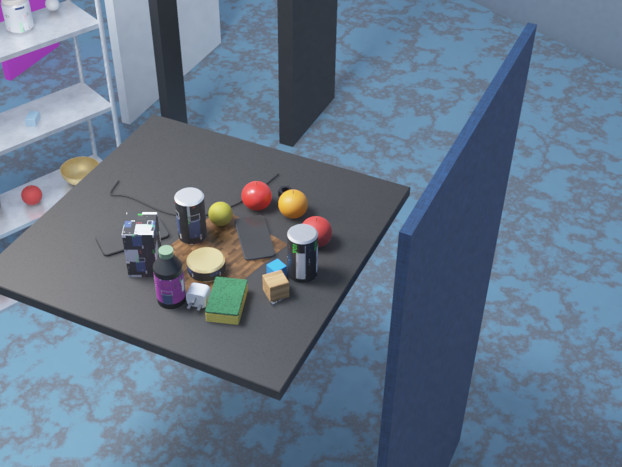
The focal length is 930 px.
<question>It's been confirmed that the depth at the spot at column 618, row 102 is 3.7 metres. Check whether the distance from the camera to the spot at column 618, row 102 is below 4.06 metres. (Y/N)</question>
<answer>Y</answer>
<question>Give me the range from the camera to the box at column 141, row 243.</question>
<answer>It's 1.71 metres away.</answer>
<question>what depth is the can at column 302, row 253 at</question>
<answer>1.7 metres from the camera.</answer>
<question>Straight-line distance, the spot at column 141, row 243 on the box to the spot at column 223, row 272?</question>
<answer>I get 0.17 metres.</answer>
